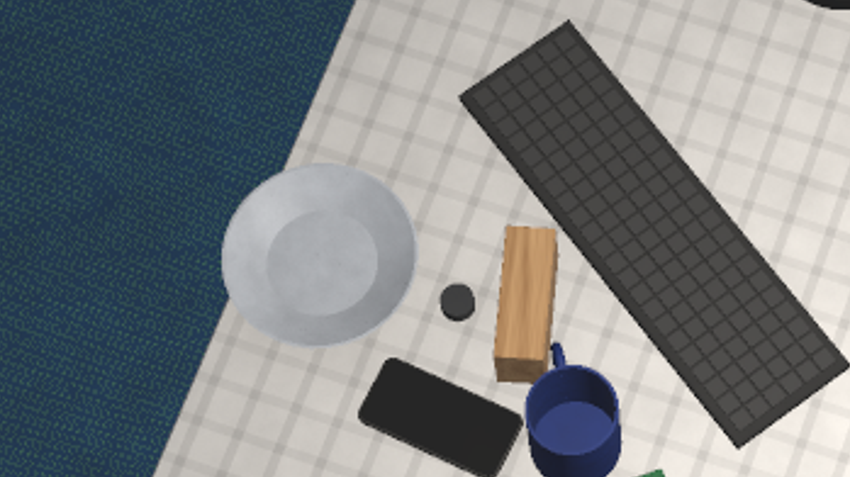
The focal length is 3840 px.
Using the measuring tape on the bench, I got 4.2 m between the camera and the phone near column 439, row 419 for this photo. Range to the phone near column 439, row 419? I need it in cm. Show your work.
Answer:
Depth = 420.0 cm (given)
So the depth is 420.0 cm.
